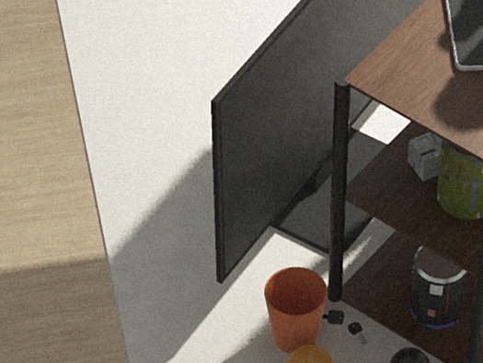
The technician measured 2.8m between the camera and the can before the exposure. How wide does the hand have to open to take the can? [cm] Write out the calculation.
Depth = 280.0 cm (as stated)
Edge pixels: (411, 285), (464, 291)
Span in the image = sqrt((464 - 411)**2 + (291 - 285)**2) = 53 px
Focal length ~ 2120 px
Actual span = depth * span in the image / focal length = 280.0 * 53 / 2120 = 7.0 cm
